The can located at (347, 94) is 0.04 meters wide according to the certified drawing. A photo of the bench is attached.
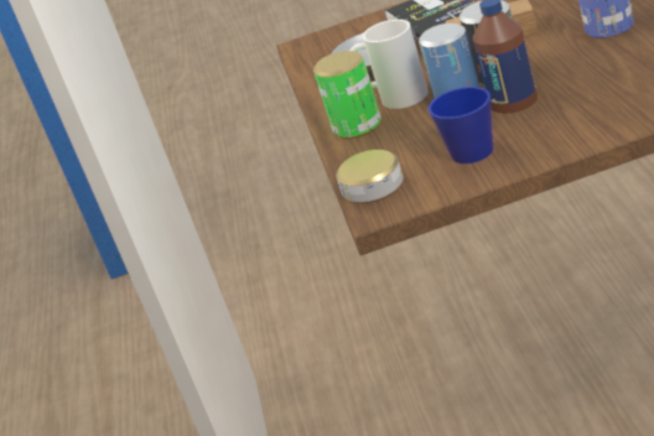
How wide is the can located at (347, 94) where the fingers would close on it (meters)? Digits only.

0.04

